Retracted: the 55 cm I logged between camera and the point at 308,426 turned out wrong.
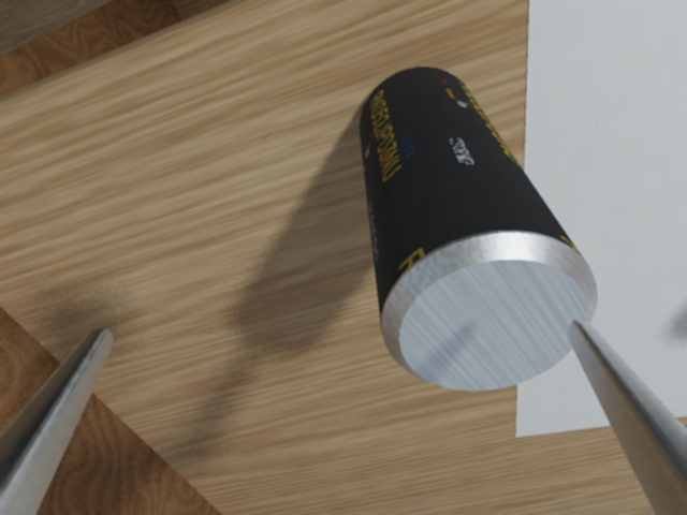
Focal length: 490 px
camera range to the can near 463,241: 10.7 cm
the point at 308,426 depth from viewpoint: 36.7 cm
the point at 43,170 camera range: 23.6 cm
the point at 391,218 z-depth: 13.3 cm
